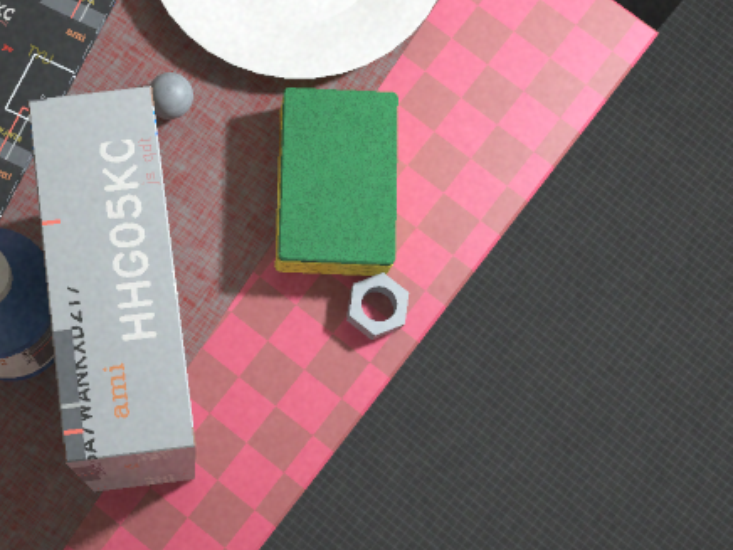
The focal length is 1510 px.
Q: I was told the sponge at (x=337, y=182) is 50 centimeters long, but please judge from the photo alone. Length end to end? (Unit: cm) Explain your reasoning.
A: Distance ≈ 86.9 cm
Edges: (335, 272), (340, 89)
Span in pixels = √((340 - 335)² + (272 - 89)²) = 183 px
Real span = distance × span in pixels / focal length = 86.9 × 183 / 1510 = 10.5 cm
